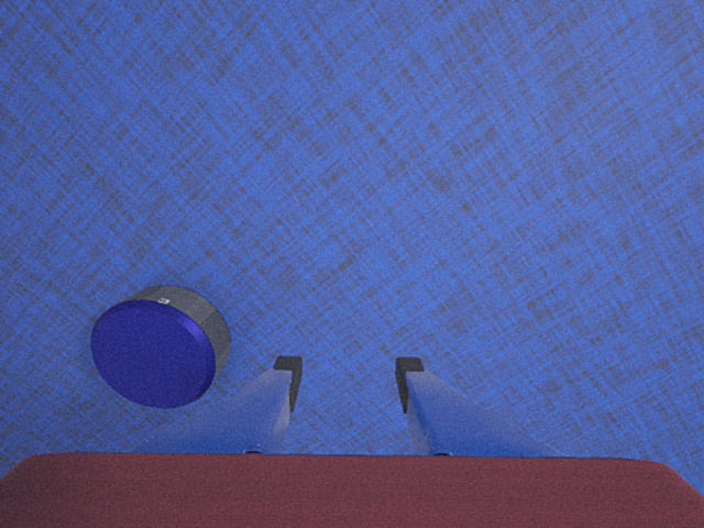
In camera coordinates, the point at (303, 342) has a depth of 24 cm.
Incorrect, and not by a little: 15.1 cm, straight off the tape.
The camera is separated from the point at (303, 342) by 15.1 cm.
